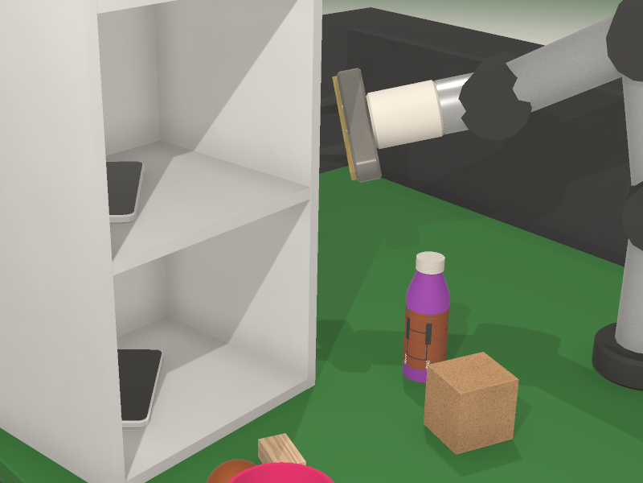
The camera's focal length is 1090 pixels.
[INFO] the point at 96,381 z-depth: 936 millimetres
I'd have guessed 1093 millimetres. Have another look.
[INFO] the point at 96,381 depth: 936 millimetres
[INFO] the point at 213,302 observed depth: 1217 millimetres
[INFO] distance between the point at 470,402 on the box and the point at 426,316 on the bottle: 138 millimetres
